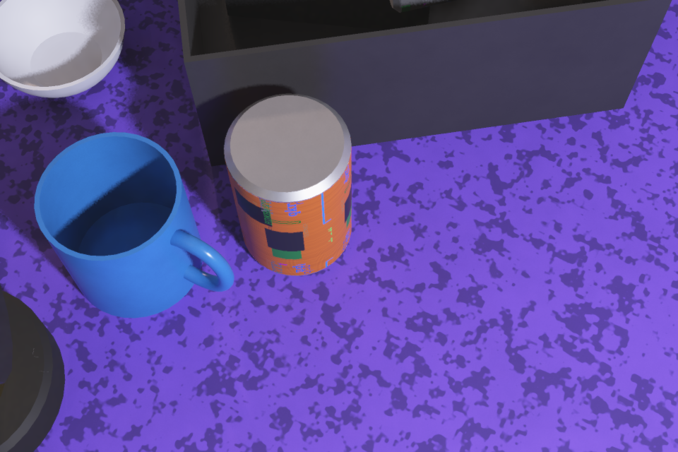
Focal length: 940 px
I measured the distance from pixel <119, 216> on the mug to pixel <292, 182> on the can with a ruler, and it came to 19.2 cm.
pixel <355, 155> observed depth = 76.3 cm
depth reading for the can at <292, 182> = 60.7 cm
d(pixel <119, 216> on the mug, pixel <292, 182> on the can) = 19.2 cm
